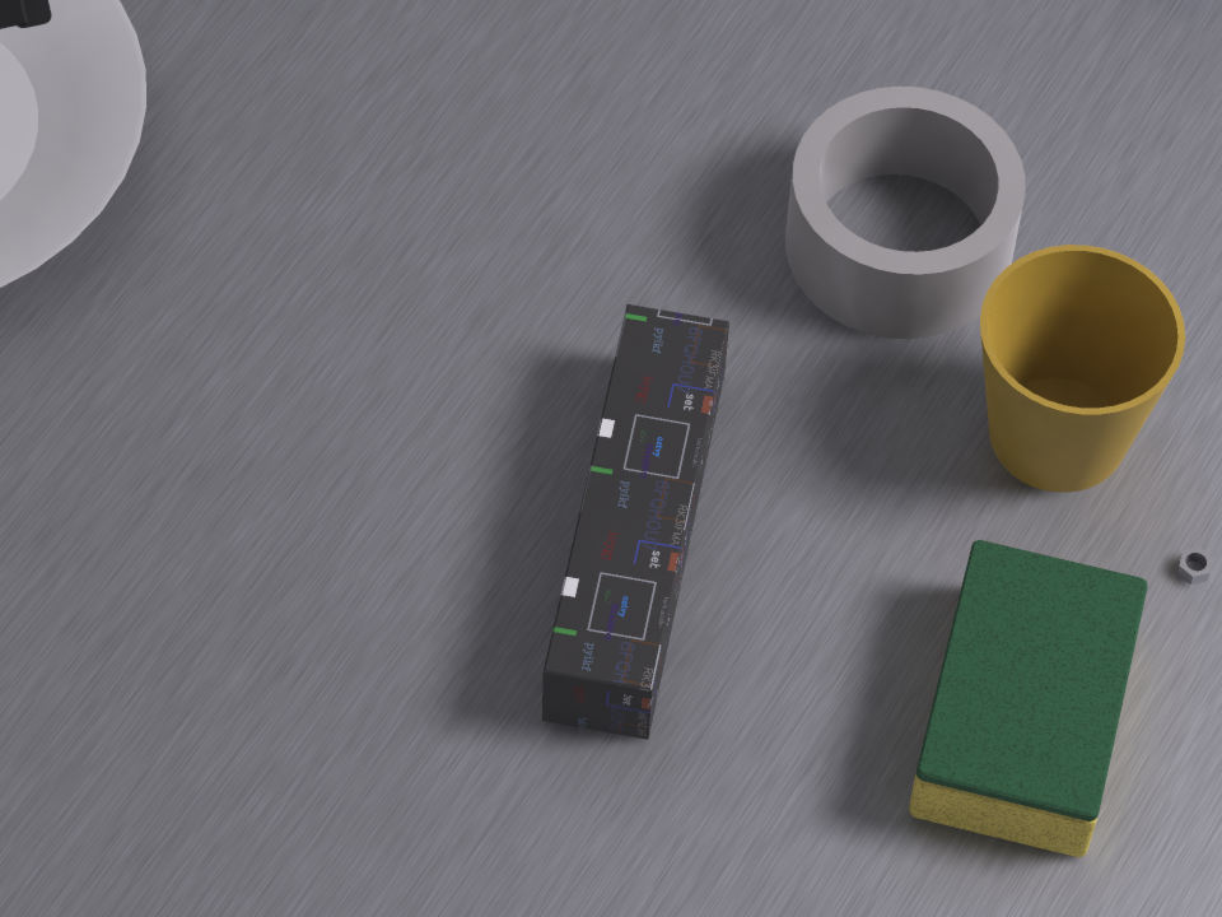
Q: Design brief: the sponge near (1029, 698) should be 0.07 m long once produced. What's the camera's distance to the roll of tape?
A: Roughly 1.63 m.
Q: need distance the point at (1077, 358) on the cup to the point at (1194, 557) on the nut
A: I get 0.1 m.
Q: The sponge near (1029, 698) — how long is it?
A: Looks like 0.12 m.
